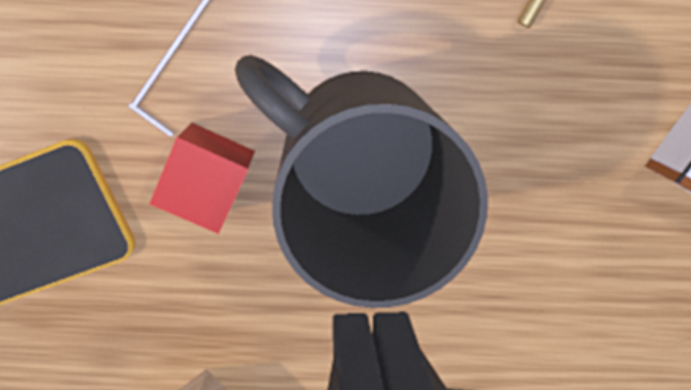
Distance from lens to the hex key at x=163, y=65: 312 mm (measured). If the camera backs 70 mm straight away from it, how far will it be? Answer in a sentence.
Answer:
Going by the figure you gave, it's 382 mm.
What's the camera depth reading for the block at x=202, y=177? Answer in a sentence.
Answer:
The distance from the camera to the block at x=202, y=177 is 296 mm.
